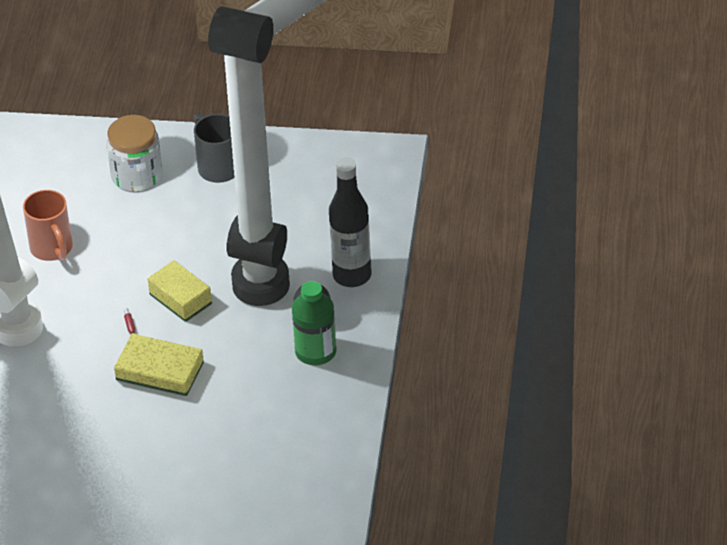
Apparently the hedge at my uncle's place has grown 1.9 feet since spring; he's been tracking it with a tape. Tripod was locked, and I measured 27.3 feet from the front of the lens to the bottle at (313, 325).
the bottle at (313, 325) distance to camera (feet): 27.3
